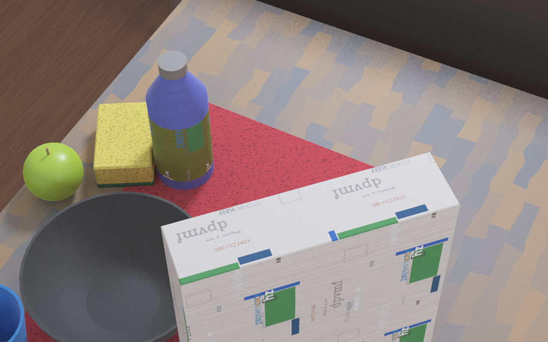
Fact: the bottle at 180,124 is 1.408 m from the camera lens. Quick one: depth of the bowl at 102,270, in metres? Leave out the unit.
1.423
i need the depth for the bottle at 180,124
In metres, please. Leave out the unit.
1.408
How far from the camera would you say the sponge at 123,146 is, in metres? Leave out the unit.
1.513
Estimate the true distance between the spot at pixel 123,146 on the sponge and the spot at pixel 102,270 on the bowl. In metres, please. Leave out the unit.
0.198
